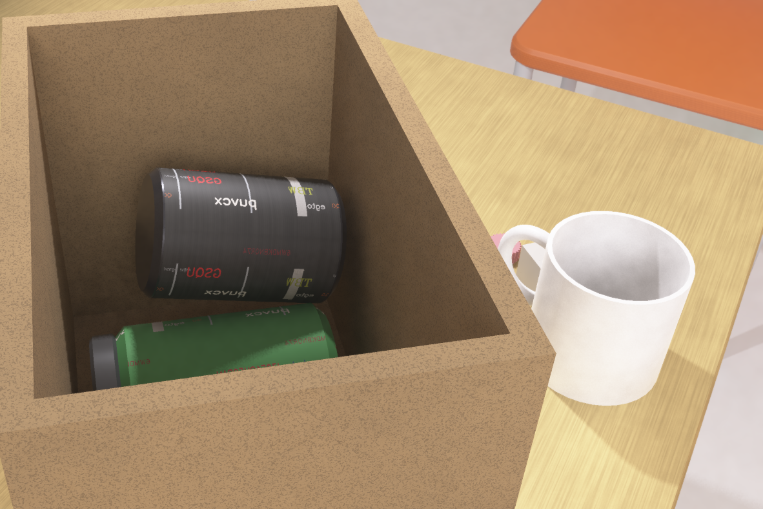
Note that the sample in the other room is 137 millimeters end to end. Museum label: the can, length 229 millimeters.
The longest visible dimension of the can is 229 millimeters.
